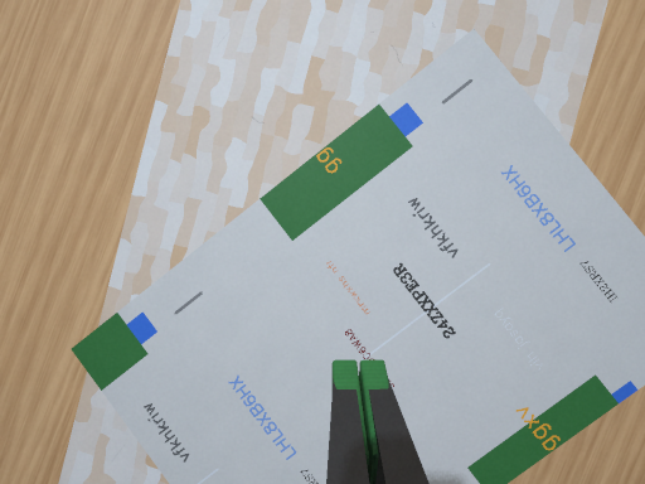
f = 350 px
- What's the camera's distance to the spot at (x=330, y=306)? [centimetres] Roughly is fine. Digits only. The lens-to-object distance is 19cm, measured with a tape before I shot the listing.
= 19
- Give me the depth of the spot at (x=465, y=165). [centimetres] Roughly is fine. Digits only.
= 19
